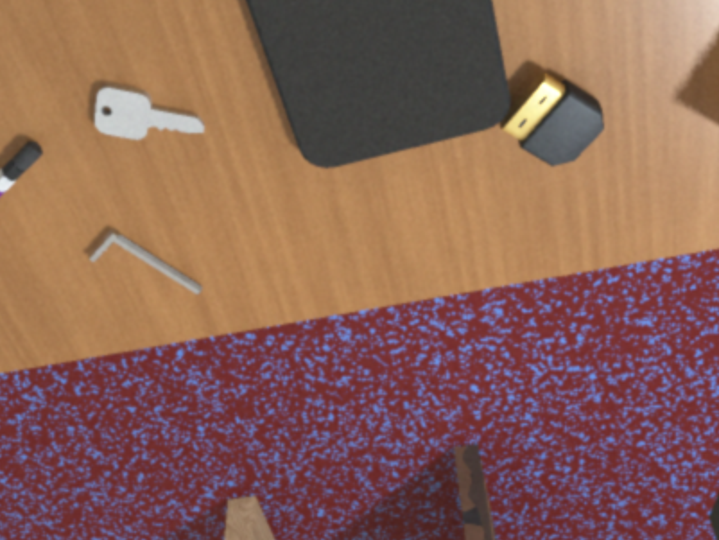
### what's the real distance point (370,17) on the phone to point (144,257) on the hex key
137 mm

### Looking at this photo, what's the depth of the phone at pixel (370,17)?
334 mm

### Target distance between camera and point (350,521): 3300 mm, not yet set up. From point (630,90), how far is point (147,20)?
172 mm

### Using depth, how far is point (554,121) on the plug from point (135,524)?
1601 mm

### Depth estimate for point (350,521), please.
1798 mm

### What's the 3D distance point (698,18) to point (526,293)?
1129 mm

